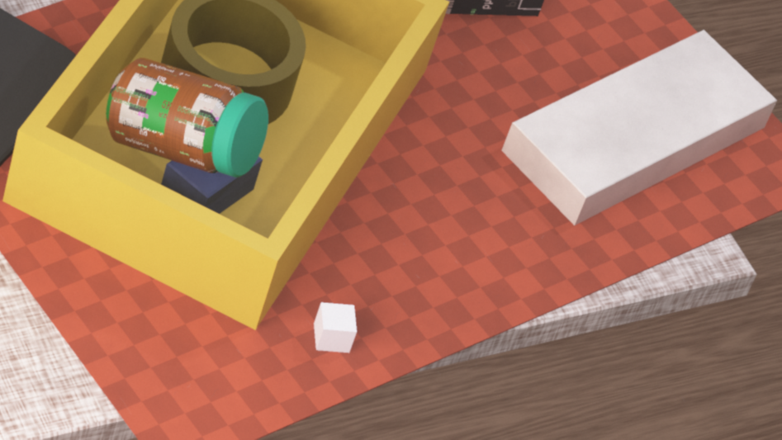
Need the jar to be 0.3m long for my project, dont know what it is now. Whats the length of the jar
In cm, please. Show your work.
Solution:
Distance ≈ 226.8 cm
Endpoints: (110, 93), (263, 142)
Span in the image = √((263 - 110)² + (142 - 93)²) = 161 px
Focal length ≈ 3250 px
Physical span = distance × span in the image / focal length = 226.8 × 161 / 3250 = 11.2 cm
